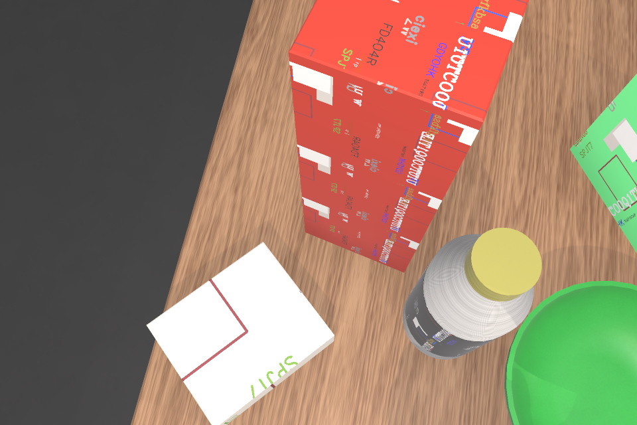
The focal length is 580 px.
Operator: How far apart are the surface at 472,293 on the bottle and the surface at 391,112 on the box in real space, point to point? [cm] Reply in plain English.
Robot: 9.7 centimetres
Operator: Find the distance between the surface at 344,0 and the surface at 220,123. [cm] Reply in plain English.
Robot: My estimate is 23.3 centimetres.
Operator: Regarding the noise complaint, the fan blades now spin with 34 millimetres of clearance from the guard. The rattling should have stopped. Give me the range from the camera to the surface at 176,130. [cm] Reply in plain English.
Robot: Its depth is about 114.1 centimetres.
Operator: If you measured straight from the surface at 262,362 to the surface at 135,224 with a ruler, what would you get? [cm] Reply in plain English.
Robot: approx 79.4 centimetres
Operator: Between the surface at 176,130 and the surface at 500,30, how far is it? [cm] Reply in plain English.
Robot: Roughly 99.8 centimetres.
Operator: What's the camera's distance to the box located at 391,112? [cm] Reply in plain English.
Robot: Approximately 21.6 centimetres.
